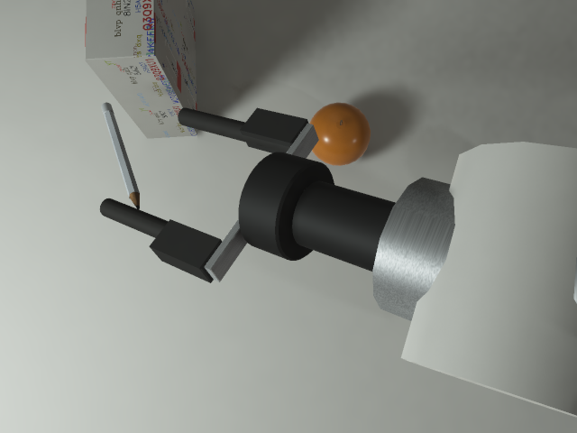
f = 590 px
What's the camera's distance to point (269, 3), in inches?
28.9
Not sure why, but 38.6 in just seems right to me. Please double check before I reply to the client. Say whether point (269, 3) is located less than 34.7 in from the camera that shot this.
yes
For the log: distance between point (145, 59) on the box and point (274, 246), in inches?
9.3
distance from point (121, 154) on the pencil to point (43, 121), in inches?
11.6
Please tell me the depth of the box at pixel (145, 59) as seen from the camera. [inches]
19.9
